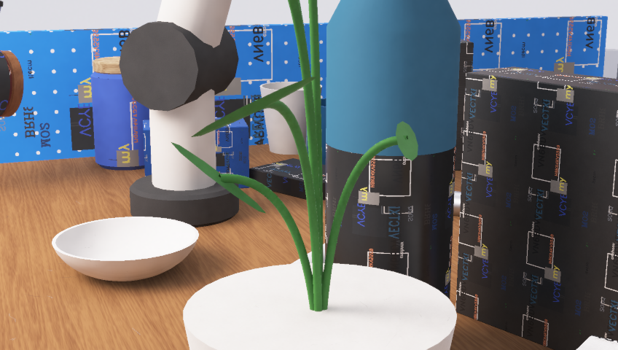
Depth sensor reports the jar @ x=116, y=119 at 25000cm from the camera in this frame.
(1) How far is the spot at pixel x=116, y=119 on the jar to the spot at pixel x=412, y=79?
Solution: approximately 68.4cm
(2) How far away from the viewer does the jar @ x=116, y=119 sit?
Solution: It looks closer to 117.5cm, so I'd double-check that 25000cm.
